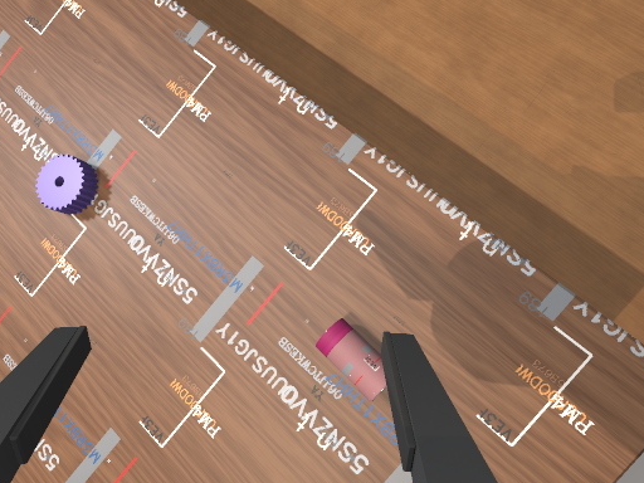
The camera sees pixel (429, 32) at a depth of 1.015 metres.
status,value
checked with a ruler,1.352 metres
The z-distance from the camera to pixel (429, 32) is 1.352 metres.
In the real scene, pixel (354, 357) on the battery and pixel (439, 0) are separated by 1.216 metres, point to point.
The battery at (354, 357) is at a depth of 0.426 metres.
